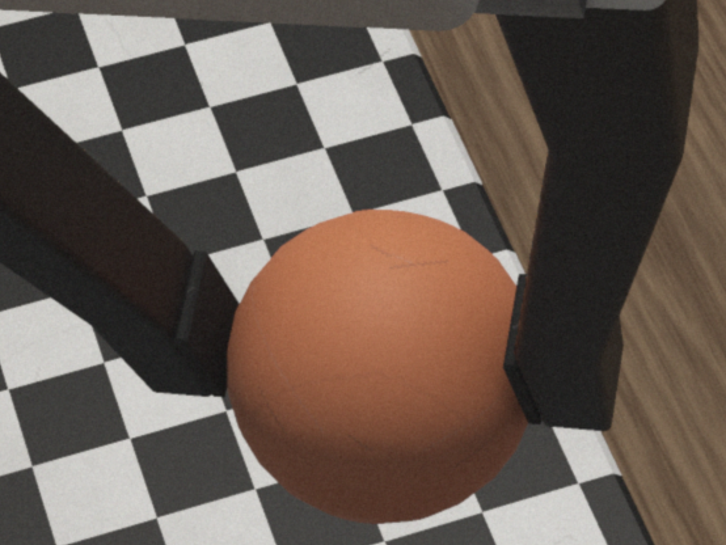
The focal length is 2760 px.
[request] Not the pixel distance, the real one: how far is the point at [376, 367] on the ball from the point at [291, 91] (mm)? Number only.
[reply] 289
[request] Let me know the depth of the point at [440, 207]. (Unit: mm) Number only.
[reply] 616
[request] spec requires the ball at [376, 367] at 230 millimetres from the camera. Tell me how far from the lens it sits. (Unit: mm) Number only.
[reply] 356
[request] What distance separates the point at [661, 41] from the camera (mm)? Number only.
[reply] 261
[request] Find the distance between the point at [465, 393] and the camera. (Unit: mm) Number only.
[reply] 359
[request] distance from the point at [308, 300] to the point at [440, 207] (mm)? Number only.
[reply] 257
